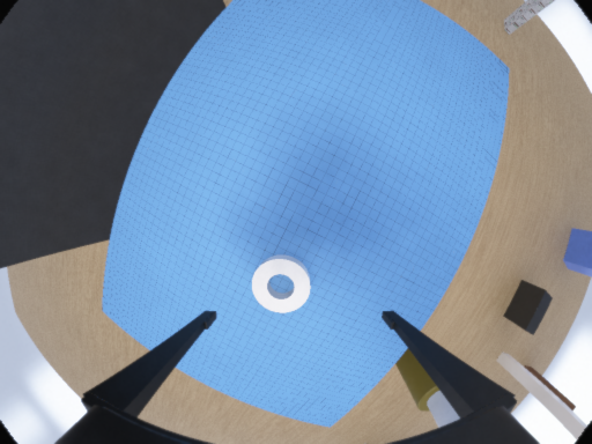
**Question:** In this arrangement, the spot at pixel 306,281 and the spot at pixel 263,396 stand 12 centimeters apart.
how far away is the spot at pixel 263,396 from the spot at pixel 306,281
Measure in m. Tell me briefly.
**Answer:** No need to estimate: it's 0.12 meters.

